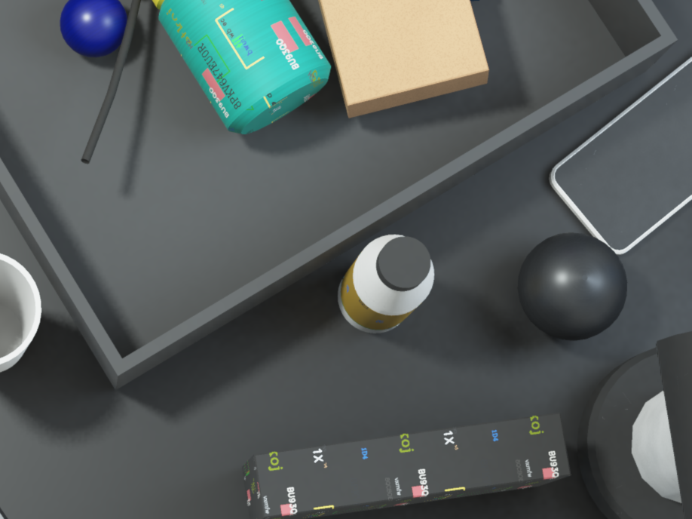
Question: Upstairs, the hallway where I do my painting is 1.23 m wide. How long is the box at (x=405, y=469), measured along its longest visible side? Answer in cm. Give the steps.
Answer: Distance ≈ 128.1 cm
Opposite edges: (246, 491), (565, 446)
Span in pixels = √((565 − 246)² + (491 − 446)²) = 322 px
Focal length ≈ 2180 px
True span = distance × span in pixels / focal length = 128.1 × 322 / 2180 = 18.9 cm
